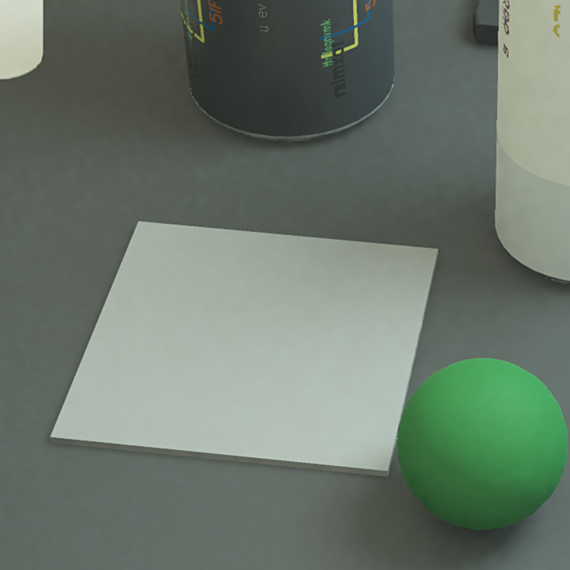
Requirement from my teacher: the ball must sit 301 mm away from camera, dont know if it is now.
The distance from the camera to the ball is 462 mm.
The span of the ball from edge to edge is 42 mm.
